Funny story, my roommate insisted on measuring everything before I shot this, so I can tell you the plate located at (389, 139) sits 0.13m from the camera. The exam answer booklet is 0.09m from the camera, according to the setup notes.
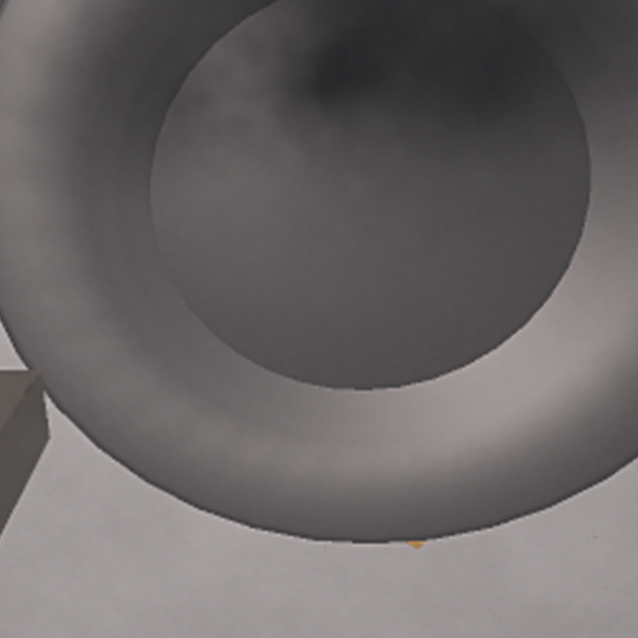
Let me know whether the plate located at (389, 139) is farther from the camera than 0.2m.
no
